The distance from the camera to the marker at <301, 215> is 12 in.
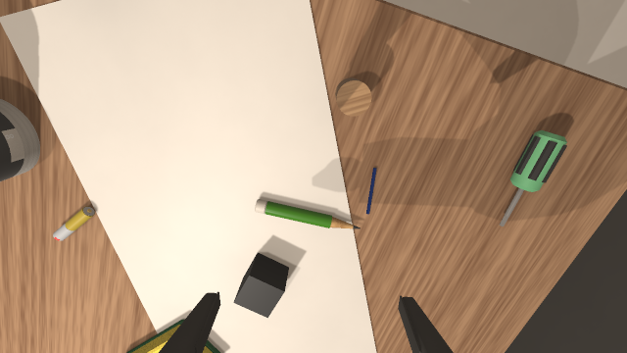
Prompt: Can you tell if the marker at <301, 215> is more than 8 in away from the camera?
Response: yes

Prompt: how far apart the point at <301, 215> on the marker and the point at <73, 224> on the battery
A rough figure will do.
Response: 9 in

